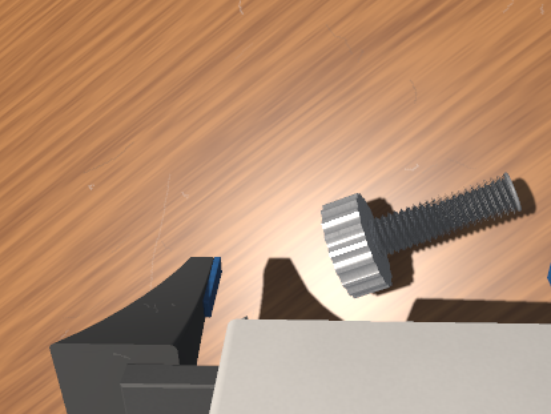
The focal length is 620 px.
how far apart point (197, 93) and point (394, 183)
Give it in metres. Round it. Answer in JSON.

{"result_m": 0.08}

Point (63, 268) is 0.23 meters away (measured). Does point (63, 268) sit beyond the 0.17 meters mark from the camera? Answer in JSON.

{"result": true}

